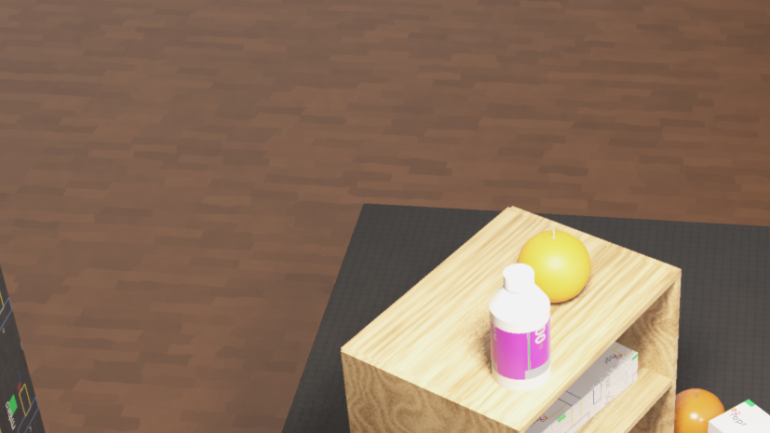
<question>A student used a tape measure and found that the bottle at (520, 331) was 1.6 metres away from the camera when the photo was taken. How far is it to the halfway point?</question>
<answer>0.8 metres.</answer>
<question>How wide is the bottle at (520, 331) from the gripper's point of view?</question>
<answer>0.06 metres.</answer>
